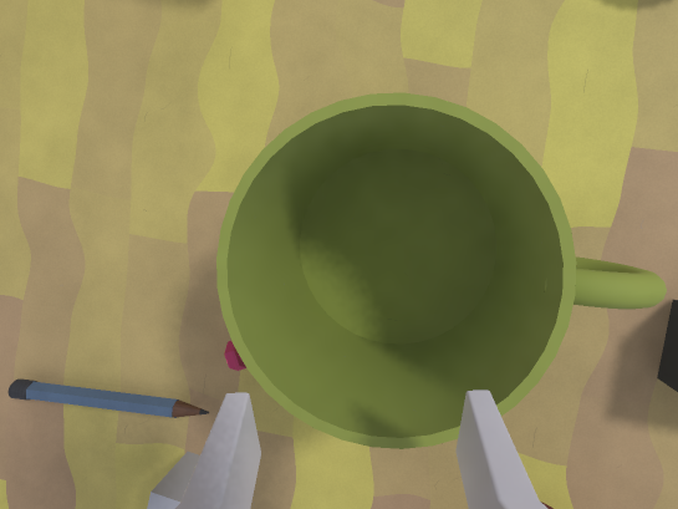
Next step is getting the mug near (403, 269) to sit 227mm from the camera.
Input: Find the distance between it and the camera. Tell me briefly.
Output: 187mm, roughly.
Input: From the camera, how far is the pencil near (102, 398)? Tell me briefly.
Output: Its depth is about 212mm.
